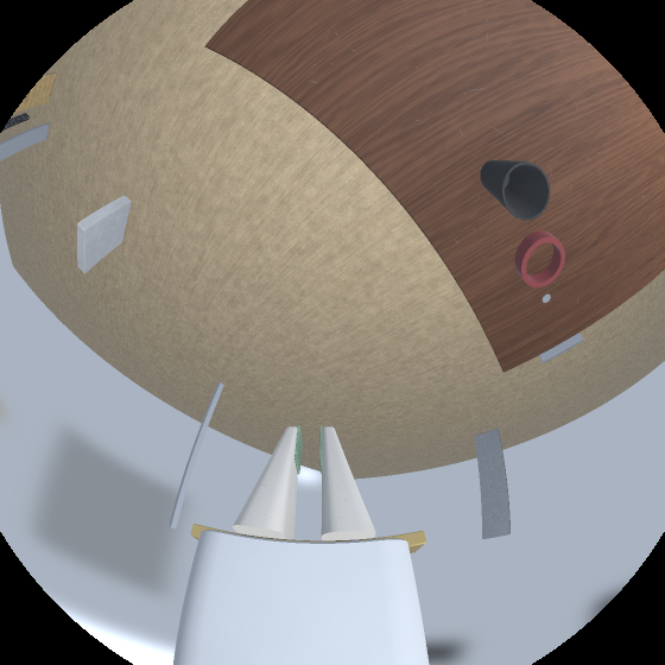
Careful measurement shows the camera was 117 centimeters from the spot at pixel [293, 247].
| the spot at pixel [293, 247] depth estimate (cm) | 117 |
